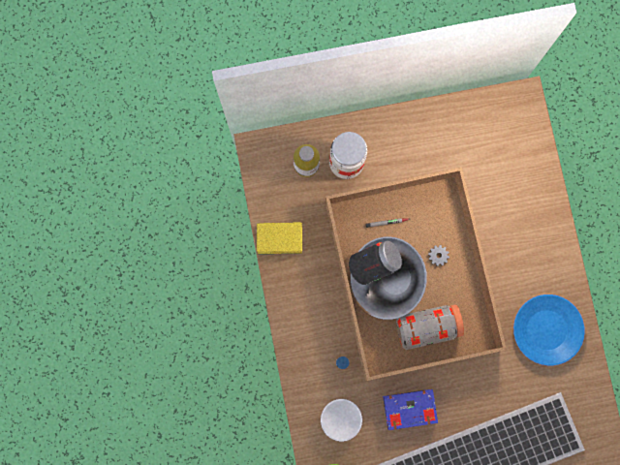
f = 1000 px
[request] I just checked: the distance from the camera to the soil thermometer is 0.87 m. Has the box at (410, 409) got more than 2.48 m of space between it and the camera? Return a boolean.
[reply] false
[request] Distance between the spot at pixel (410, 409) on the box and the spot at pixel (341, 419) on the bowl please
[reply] 0.15 m
